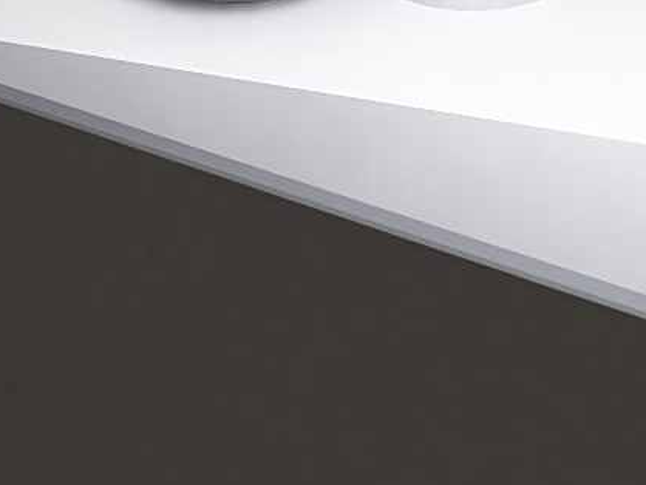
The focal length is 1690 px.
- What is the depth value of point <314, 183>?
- The depth of point <314, 183> is 63.6 centimeters.
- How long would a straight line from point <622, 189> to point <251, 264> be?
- A straight line from point <622, 189> to point <251, 264> would be 19.6 centimeters long.
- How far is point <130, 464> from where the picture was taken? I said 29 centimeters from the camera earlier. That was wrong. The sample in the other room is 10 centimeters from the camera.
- The distance between the lens and point <130, 464> is 50.8 centimeters.
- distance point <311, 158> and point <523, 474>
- A string stretched from point <311, 158> to point <523, 474> would measure 24.5 centimeters.
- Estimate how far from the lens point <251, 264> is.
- The depth at point <251, 264> is 43.2 centimeters.
